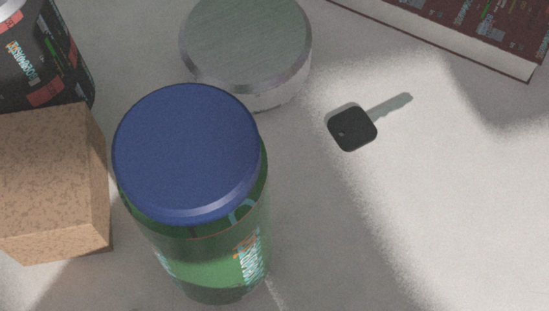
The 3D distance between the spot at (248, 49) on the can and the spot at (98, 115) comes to 11 centimetres.
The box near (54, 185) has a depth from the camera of 34 centimetres.
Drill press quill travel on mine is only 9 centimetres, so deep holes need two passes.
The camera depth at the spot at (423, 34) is 44 centimetres.
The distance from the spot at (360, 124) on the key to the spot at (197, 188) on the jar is 19 centimetres.
